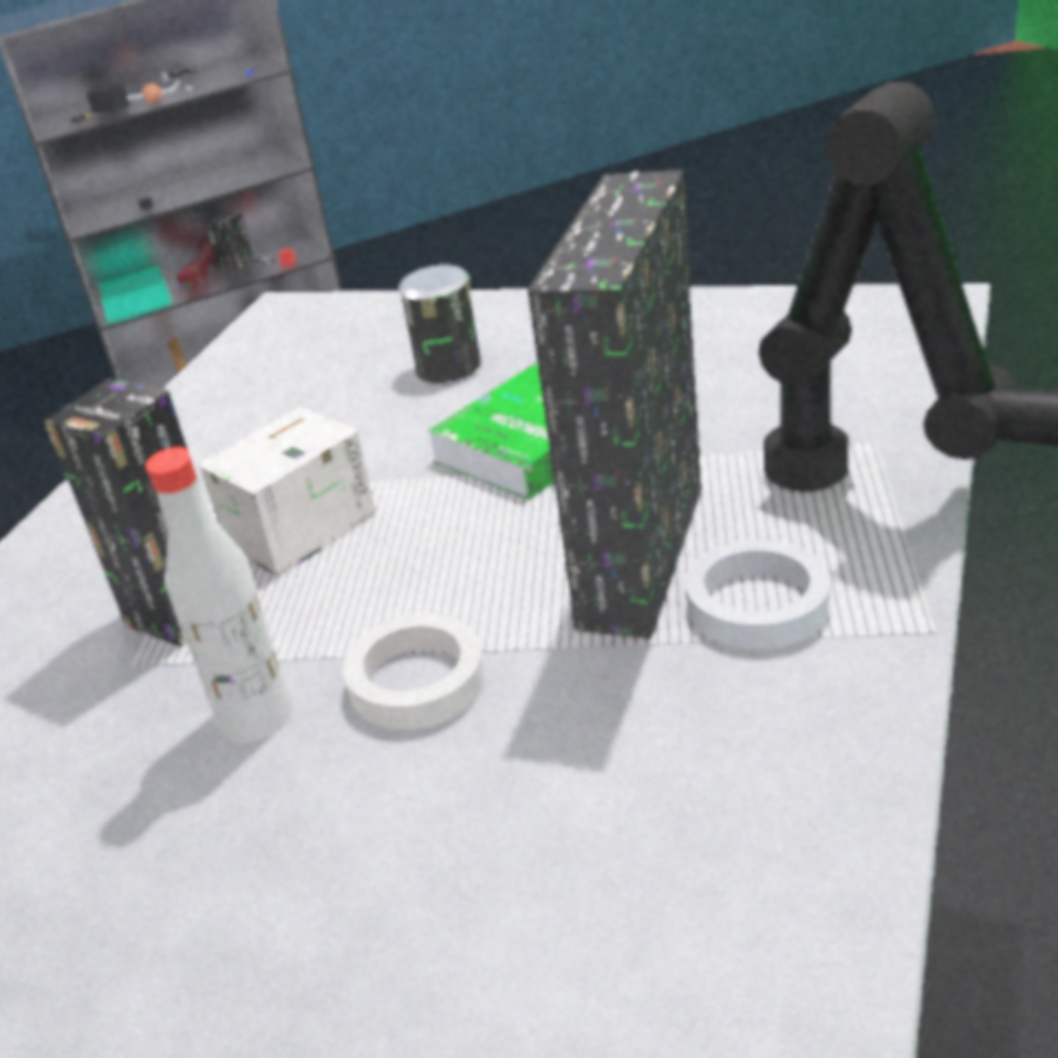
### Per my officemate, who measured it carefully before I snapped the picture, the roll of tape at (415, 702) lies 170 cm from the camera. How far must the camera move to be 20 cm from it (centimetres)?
150 cm

